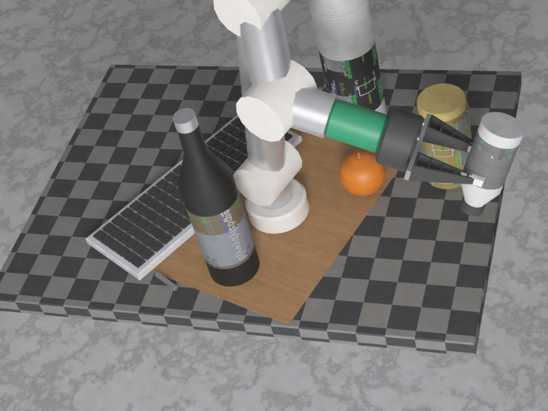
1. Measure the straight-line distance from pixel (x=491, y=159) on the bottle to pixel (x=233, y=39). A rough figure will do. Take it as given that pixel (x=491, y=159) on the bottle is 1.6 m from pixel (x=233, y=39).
The answer is 1.6 m.
